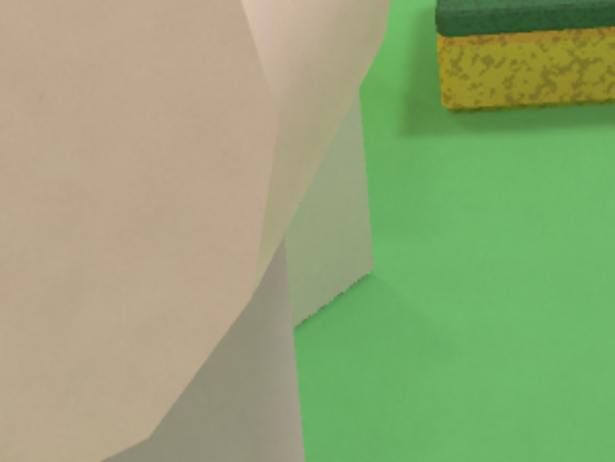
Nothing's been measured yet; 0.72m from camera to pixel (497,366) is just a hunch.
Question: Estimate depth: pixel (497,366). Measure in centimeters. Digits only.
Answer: 72.6

